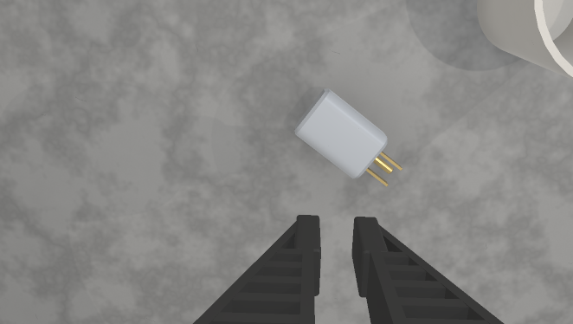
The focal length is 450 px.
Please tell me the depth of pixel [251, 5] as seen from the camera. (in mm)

266 millimeters or so.

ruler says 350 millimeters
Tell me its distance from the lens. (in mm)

You said it's 350 millimeters.

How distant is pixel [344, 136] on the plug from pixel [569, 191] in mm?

It comes to 205 millimeters.

